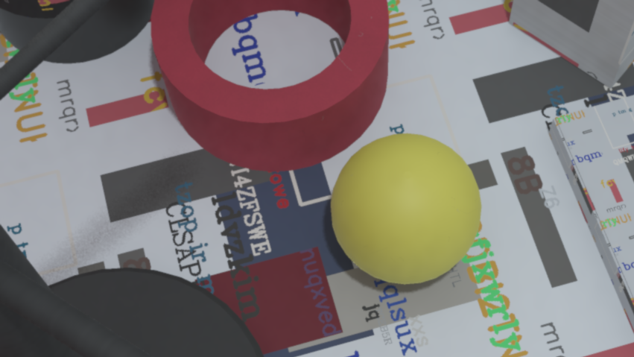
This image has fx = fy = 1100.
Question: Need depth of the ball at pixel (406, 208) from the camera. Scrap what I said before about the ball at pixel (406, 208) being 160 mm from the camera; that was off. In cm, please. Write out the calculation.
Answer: True size: about 6.5 cm
Endpoints: (331, 208), (480, 208)
Apparent size = 480 - 331 = 149 px
Depth = focal length * true size / apparent size = 1100 * 6.5 / 149 = 48.0 cm
